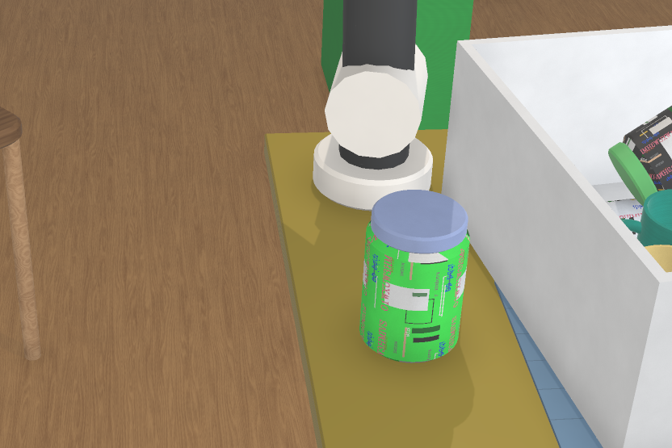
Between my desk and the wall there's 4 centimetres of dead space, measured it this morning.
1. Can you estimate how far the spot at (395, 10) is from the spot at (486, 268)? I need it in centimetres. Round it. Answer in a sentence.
It comes to 25 centimetres.
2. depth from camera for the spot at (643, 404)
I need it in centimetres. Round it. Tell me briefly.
91 centimetres.
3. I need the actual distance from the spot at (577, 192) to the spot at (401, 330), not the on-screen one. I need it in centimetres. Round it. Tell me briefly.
Roughly 18 centimetres.
